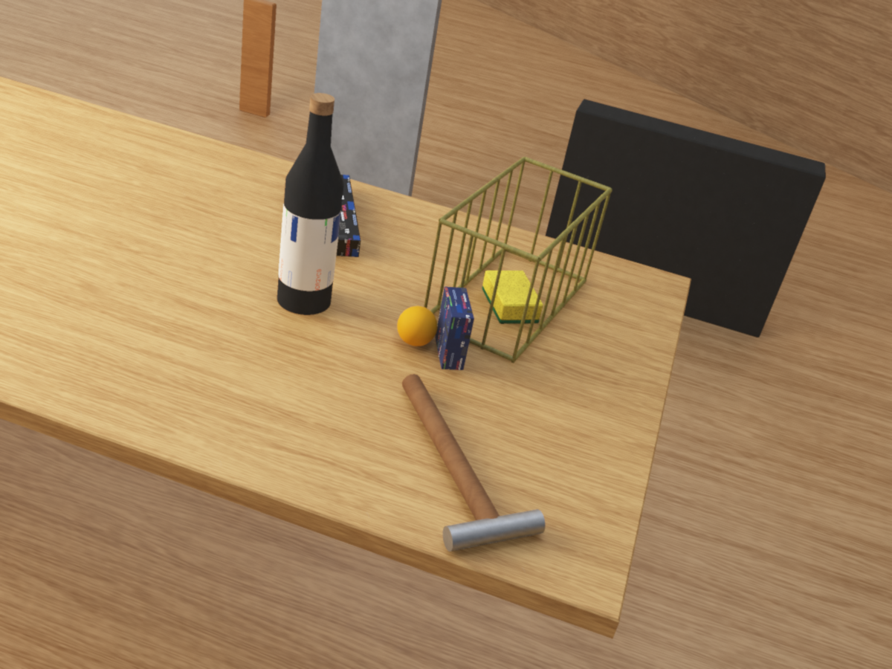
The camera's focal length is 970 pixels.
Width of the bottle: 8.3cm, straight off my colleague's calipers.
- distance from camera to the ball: 146.2cm
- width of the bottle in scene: 8.3cm
